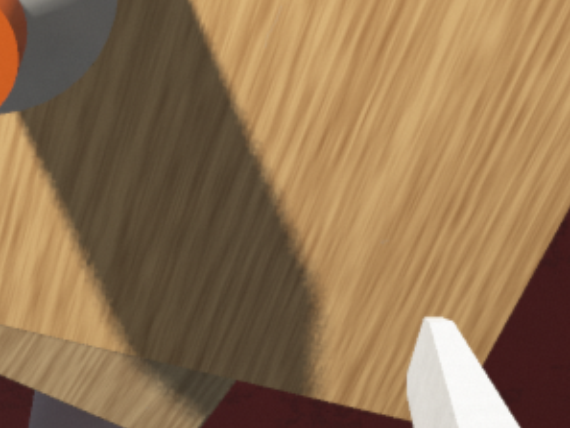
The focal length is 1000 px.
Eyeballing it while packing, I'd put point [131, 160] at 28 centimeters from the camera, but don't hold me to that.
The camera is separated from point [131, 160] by 33 centimeters.
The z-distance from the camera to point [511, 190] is 35 centimeters.
